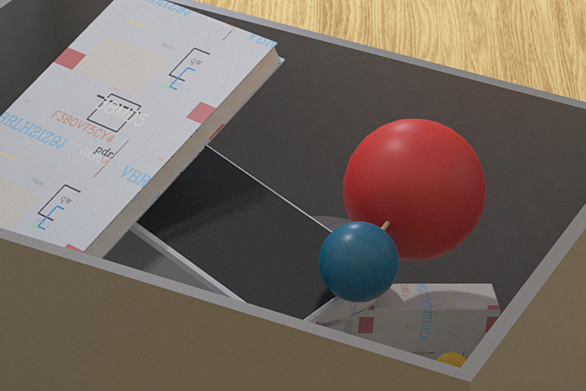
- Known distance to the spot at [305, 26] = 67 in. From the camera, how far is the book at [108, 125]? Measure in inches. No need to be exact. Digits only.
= 49
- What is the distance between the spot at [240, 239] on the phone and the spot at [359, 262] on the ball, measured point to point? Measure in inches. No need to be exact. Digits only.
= 3
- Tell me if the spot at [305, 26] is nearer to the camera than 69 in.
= yes
